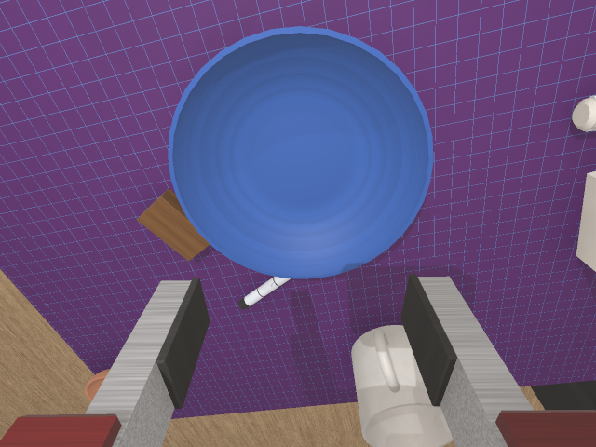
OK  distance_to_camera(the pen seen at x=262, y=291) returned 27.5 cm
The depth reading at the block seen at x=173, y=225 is 23.4 cm.
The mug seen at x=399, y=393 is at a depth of 24.9 cm.
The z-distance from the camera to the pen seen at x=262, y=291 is 27.5 cm.
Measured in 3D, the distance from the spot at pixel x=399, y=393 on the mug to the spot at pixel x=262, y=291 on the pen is 13.8 cm.
